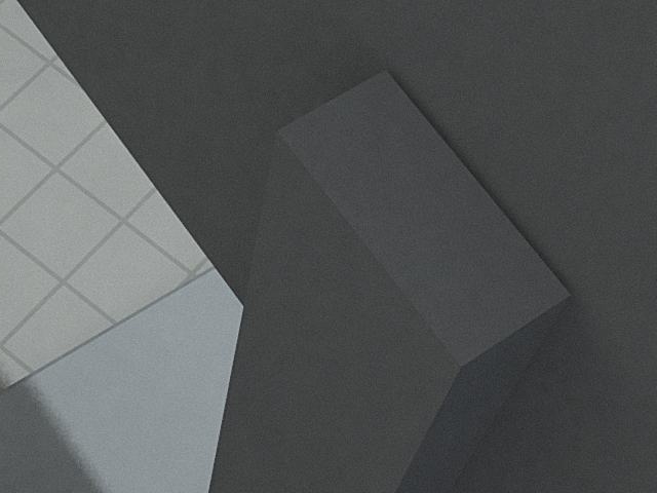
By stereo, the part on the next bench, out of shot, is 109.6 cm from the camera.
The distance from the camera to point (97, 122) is 60.9 cm.
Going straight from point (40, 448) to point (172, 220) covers 10.3 cm.
